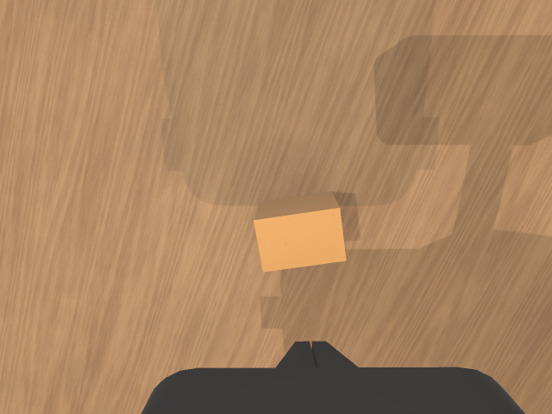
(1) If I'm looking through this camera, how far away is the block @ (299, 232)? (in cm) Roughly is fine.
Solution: around 15 cm
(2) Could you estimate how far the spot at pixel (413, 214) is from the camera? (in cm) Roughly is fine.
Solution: around 17 cm
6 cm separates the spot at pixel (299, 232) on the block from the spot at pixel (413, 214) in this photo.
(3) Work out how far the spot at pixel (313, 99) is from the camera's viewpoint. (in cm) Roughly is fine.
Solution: around 16 cm
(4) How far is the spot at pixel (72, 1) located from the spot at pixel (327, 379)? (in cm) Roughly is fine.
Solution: around 17 cm
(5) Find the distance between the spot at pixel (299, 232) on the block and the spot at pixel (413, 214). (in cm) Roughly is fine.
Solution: 6 cm
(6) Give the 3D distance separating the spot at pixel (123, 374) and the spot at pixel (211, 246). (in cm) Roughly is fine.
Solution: around 9 cm
